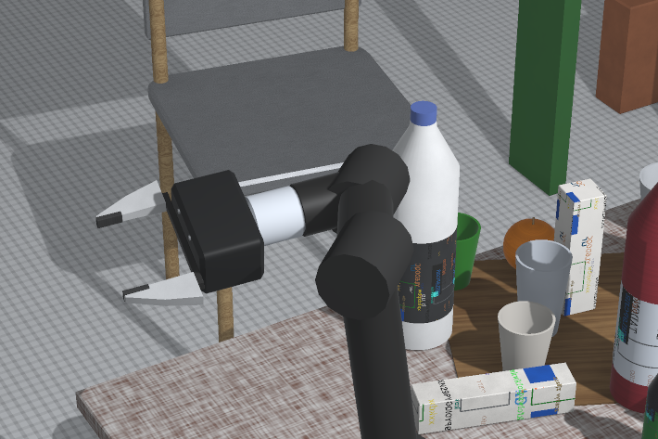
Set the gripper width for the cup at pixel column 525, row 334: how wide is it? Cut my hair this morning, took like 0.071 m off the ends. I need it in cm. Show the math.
Distance from the camera ≈ 202.7 cm
Edges: (499, 337), (553, 332)
Size in the image = sqrt((553 - 499)^2 + (337 - 332)^2) = 54 px
Focal length ≈ 1750 px
Real size = distance from the camera * size in the image / focal length = 202.7 * 54 / 1750 = 6.3 cm
